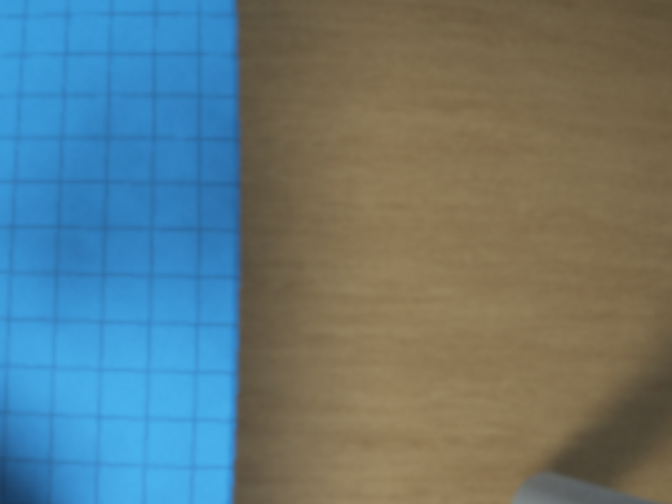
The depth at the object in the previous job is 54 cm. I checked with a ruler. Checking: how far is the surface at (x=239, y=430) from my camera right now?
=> about 83.6 cm
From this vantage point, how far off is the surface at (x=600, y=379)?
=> about 94.4 cm
